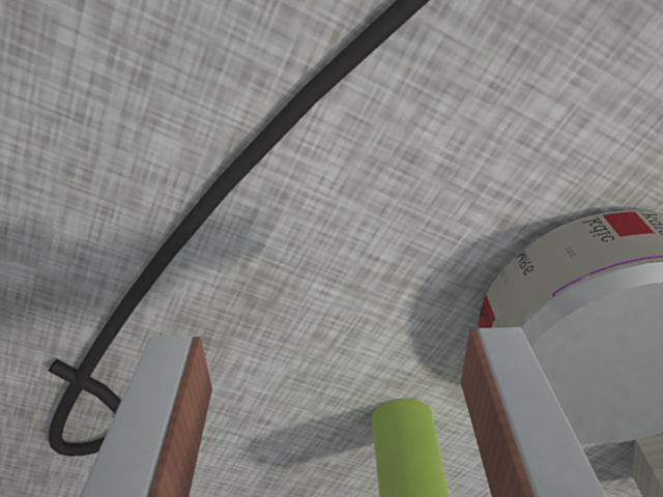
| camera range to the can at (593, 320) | 15.6 centimetres |
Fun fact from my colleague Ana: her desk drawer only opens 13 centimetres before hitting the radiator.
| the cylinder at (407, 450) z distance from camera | 20.9 centimetres |
